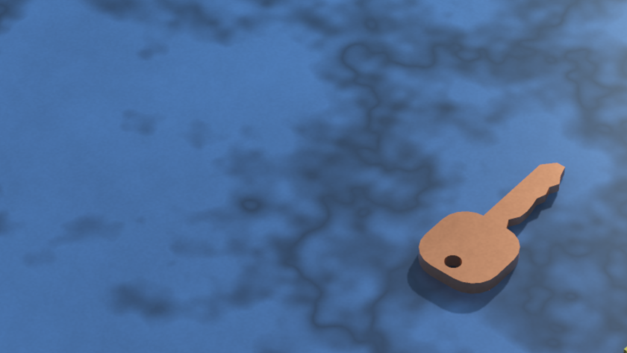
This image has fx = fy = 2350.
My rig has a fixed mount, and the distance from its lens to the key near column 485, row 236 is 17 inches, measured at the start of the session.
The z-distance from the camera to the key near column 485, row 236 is 17 inches.
